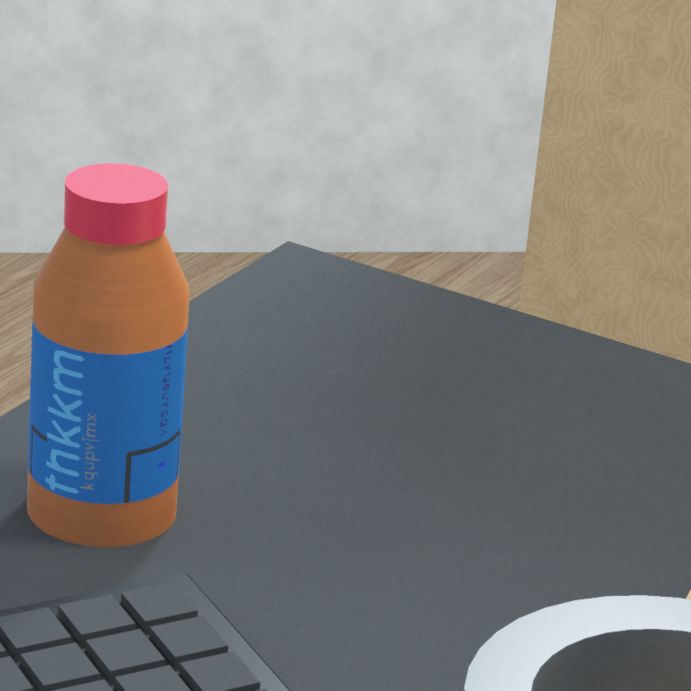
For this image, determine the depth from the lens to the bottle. 75.2 centimeters.
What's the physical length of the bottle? 11.5 centimeters.
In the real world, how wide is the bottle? 4.5 centimeters.
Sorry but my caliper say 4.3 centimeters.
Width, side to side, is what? 4.3 centimeters.
